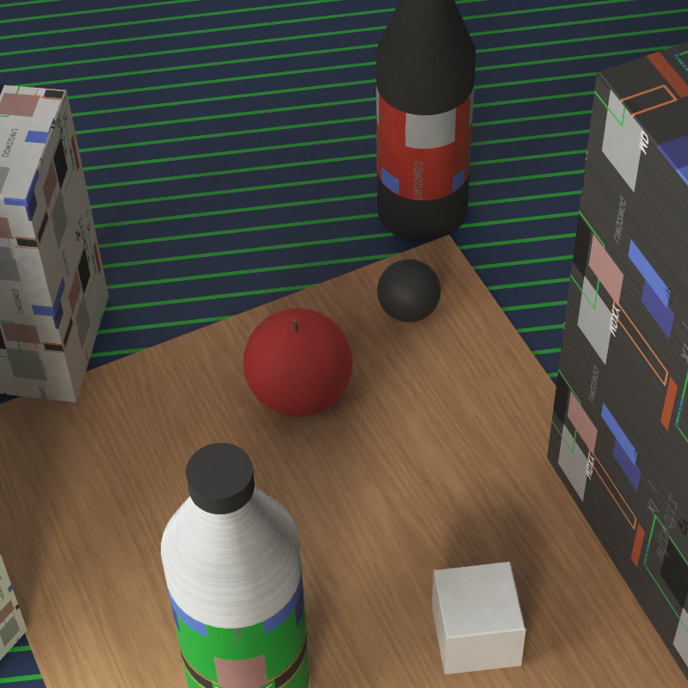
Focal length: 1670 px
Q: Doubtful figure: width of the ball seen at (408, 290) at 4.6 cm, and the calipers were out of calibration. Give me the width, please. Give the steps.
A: Depth ~ 103.6 cm
Endpoints: (377, 290), (440, 290)
Size in pixels = 440 - 377 = 63 px
Actual size = depth * size in pixels / focal length = 103.6 * 63 / 1670 = 3.9 cm
